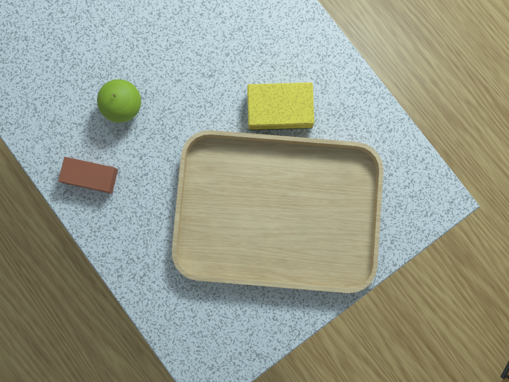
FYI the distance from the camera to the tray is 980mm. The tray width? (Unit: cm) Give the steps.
Distance ≈ 98.0 cm (your figure)
Endpoints: (176, 202), (380, 219)
Size in the image = √((380 - 176)² + (219 - 202)²) = 205 px
Focal length ≈ 690 px
Physical size = distance × size in the image / focal length = 98.0 × 205 / 690 = 29.1 cm
